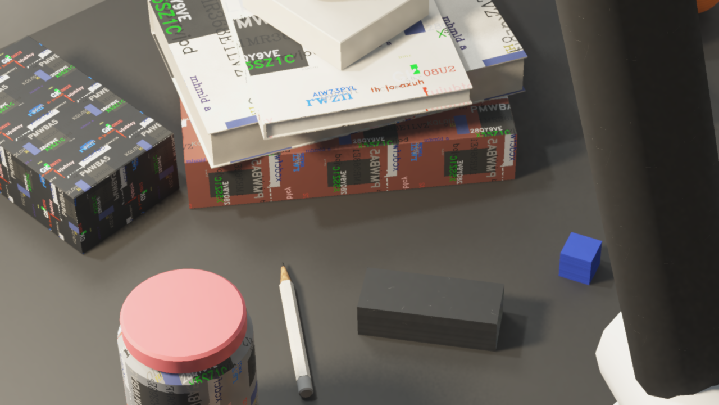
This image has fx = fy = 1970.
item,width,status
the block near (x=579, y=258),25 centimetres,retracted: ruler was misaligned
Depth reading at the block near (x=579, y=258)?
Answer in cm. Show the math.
Real span ≈ 3.1 cm
Opposite edges: (560, 252), (599, 264)
Span in the image = √((599 − 560)² + (264 − 252)²) = 41 px
Distance = focal length × real span ÷ span in the image = 1970 × 3.1 ÷ 41 = 149.0 cm
